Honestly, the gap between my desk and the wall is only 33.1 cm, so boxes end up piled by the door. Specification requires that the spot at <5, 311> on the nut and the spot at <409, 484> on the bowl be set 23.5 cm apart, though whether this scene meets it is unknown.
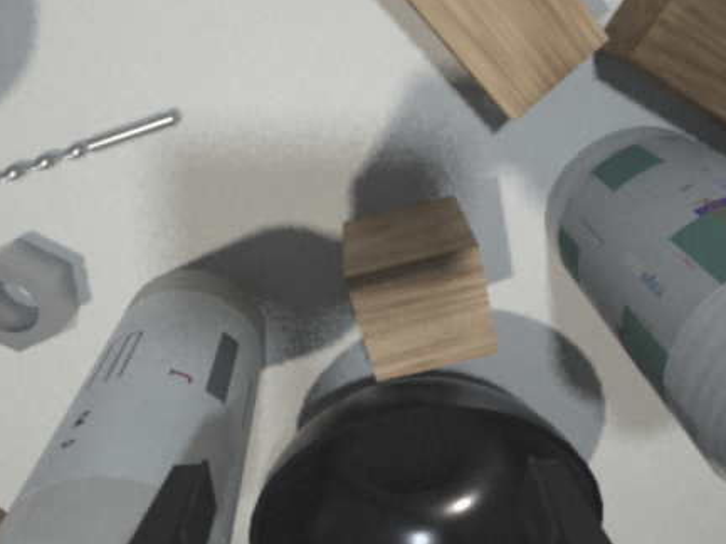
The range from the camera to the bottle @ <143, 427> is 14.5 cm.
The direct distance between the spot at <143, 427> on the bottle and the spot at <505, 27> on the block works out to 13.7 cm.
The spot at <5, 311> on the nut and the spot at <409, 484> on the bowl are 17.9 cm apart.
